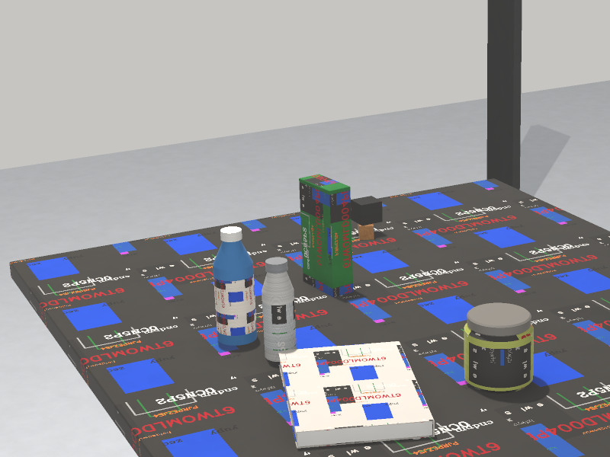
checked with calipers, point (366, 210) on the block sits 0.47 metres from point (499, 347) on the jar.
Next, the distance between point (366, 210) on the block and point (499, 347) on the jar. 0.47 metres
